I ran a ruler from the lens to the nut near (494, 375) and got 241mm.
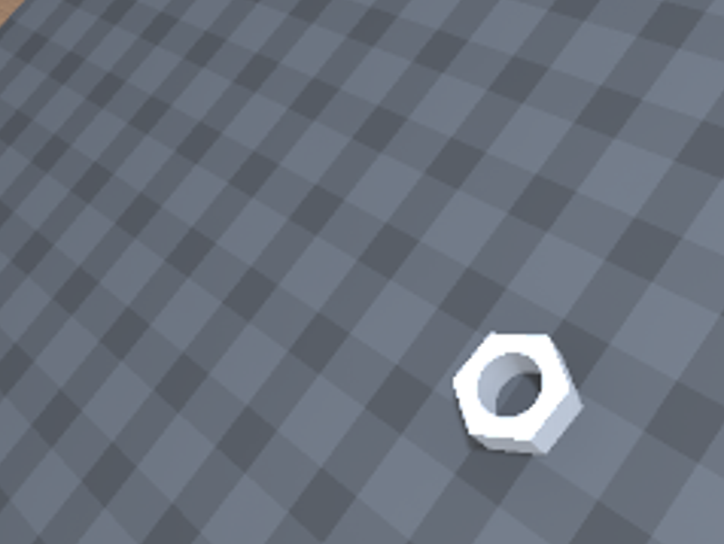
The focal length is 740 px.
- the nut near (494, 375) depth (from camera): 241mm
